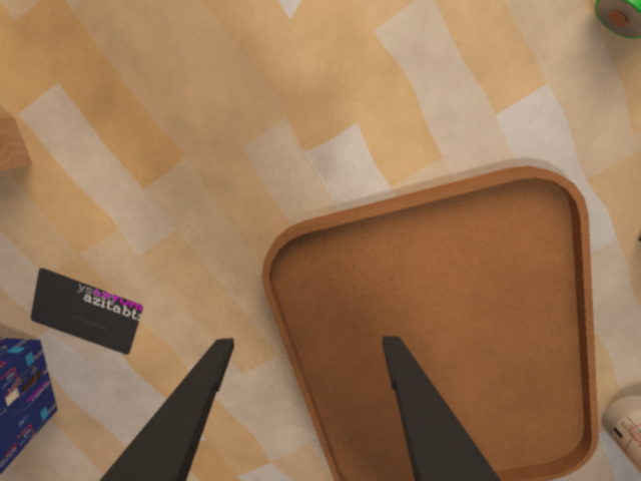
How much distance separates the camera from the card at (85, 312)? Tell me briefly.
0.321 metres.

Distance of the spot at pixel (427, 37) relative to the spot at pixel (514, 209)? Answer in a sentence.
It comes to 0.131 metres.

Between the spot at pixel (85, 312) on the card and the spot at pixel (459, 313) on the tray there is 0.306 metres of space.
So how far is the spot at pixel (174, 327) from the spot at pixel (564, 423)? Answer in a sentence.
It comes to 0.35 metres.

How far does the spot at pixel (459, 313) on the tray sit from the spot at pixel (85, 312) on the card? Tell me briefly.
Straight line: 0.306 metres.

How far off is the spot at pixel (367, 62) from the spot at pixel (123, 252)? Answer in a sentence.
It comes to 0.228 metres.

